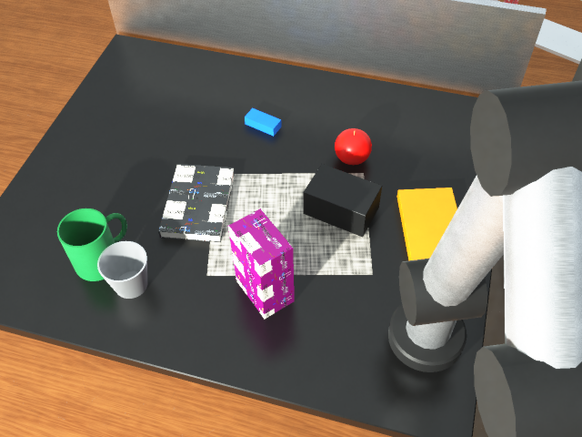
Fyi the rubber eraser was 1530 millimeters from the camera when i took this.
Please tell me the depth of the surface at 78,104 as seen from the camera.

1508 millimeters.

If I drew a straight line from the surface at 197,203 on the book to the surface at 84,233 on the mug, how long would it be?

It comes to 224 millimeters.

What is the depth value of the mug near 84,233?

Looks like 1227 millimeters.

